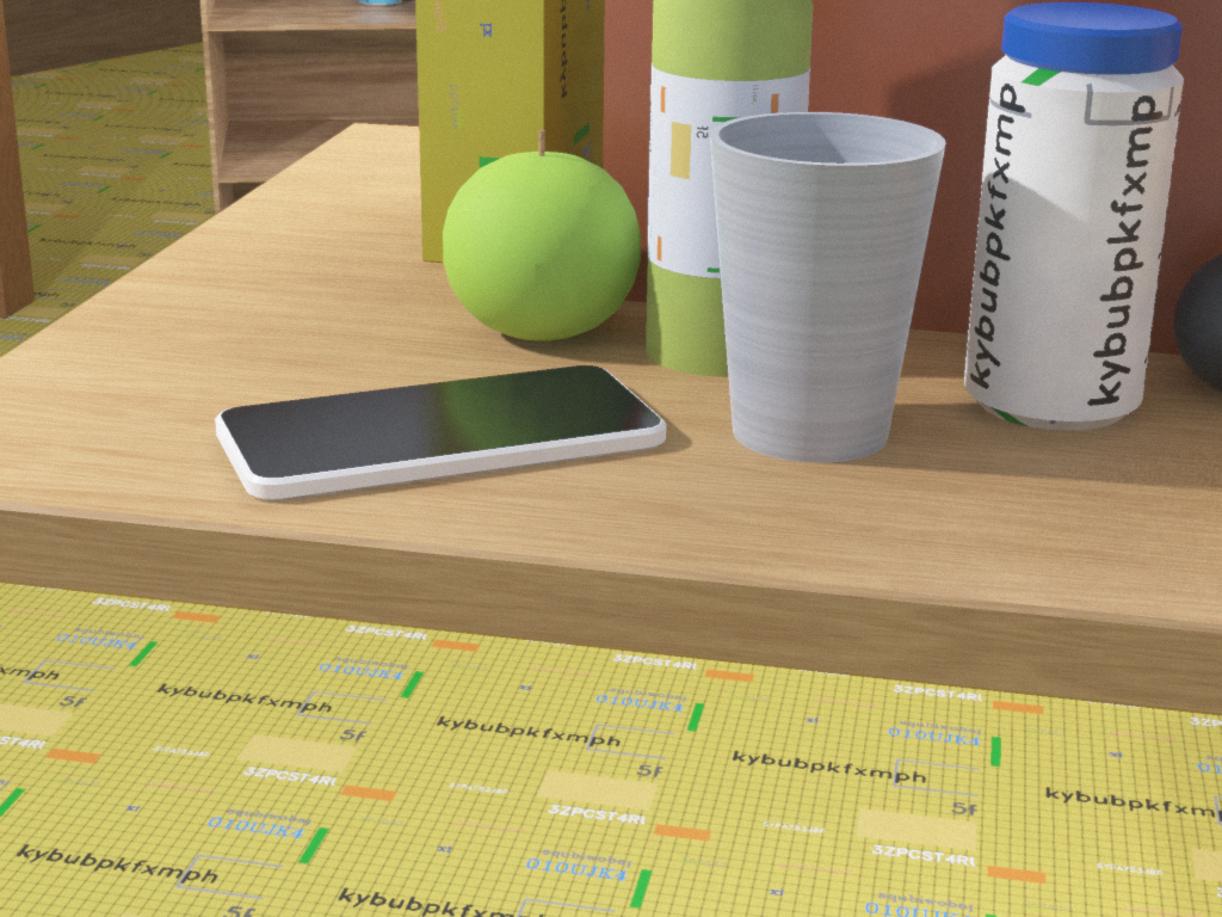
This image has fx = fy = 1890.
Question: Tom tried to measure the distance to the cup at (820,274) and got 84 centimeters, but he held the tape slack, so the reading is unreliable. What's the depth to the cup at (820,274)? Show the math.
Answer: Actual size ≈ 6.6 cm
Endpoints: (722, 287), (917, 287)
Size in pixels = 917 − 722 = 195 px
Distance = focal length × actual size / size in pixels = 1890 × 6.6 / 195 = 64.0 cm
